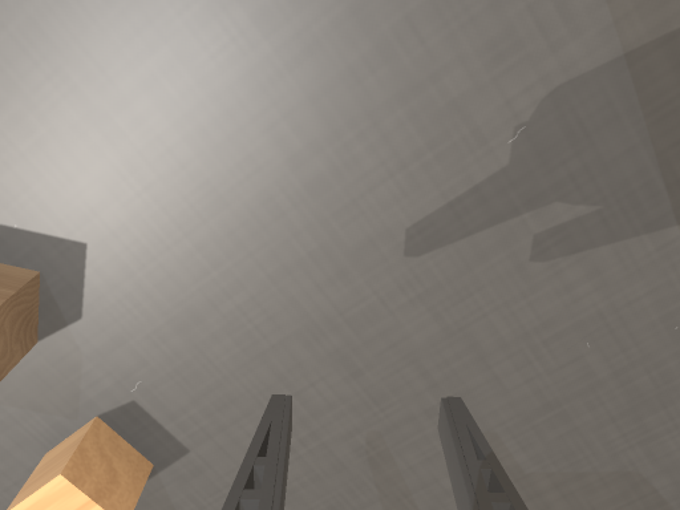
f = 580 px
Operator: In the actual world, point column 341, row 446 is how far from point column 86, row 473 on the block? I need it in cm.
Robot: ~9.4 cm.
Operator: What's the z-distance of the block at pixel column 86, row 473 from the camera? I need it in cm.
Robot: ~20.8 cm.
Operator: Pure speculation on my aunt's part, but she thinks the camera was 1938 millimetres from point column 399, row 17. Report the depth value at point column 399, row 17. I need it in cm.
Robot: ~16.9 cm.
